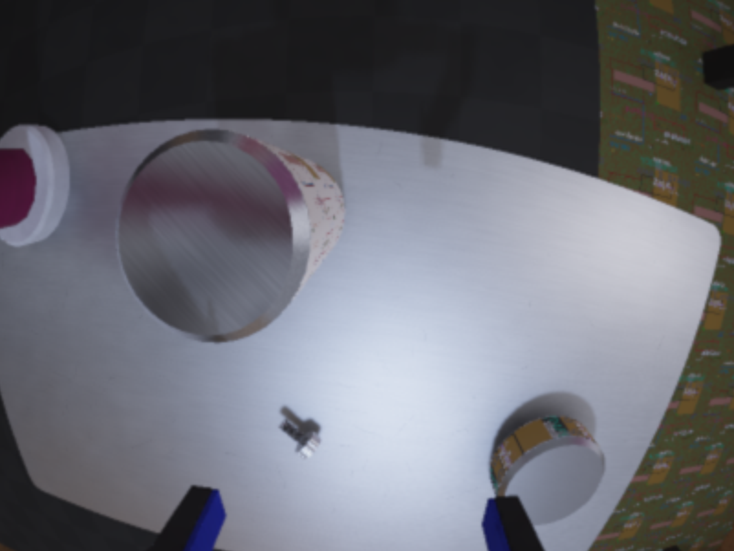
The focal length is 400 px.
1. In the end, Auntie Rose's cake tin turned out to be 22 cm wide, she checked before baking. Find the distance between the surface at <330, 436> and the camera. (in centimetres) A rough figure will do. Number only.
26
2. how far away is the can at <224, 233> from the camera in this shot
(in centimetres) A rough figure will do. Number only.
11
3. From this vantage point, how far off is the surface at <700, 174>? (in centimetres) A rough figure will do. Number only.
93
